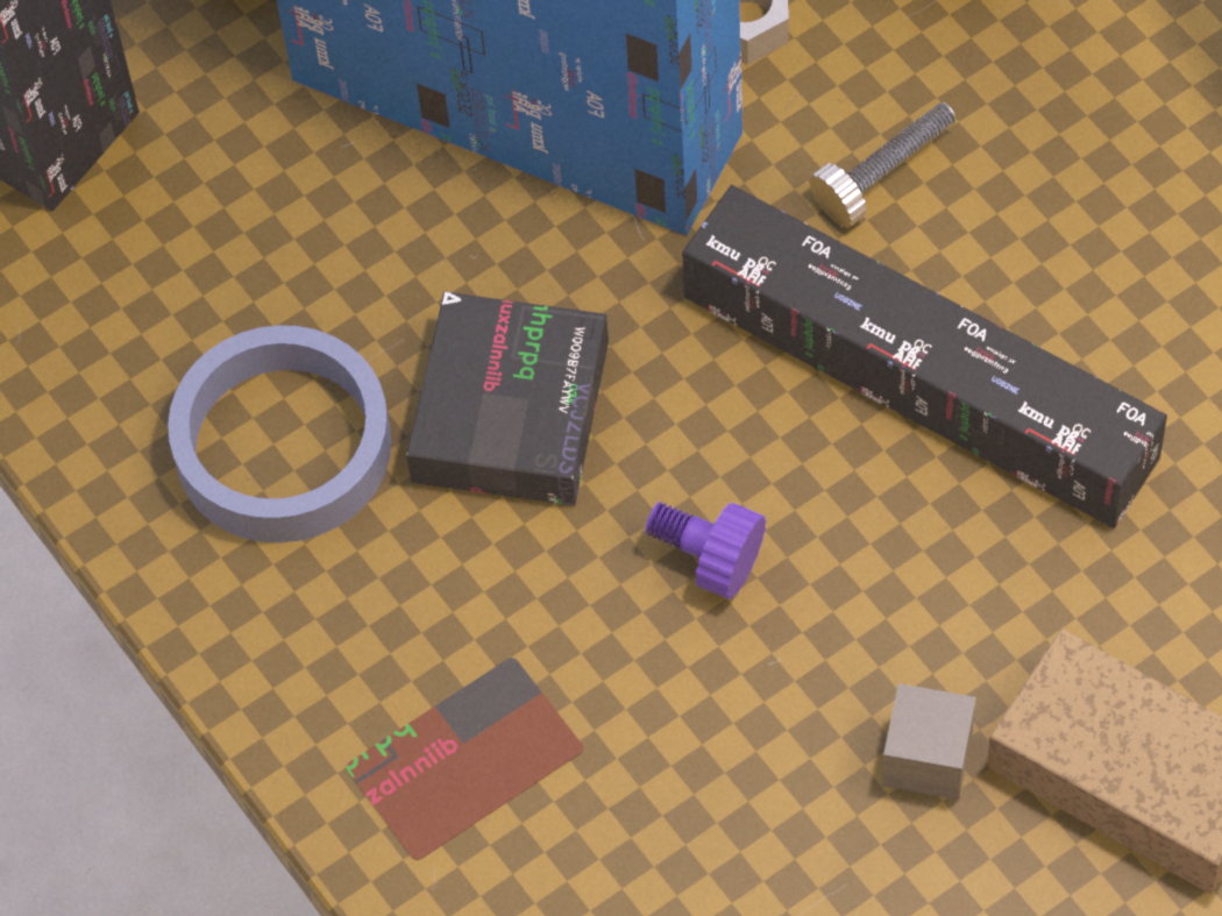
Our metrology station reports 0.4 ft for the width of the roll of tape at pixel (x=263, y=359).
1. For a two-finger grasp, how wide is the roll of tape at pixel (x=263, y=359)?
0.4 ft
